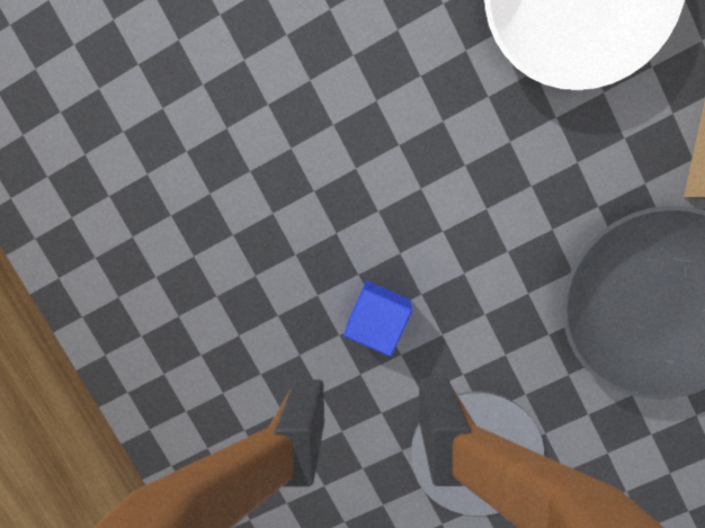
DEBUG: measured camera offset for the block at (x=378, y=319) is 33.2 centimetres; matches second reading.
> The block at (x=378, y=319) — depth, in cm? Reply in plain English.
Depth: 33.2 centimetres.
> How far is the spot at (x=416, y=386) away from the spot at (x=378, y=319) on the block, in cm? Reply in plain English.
It comes to 7.9 centimetres.
